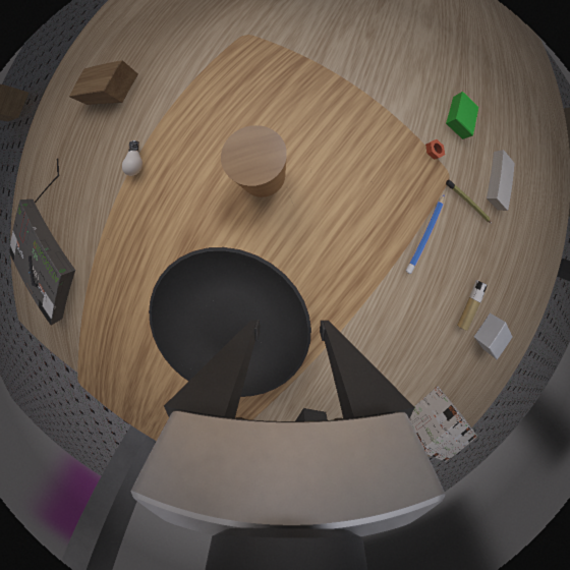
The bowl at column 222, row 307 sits 21.4 cm from the camera.
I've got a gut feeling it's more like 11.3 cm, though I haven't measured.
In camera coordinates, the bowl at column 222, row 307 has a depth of 21.4 cm.
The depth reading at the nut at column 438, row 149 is 16.7 cm.
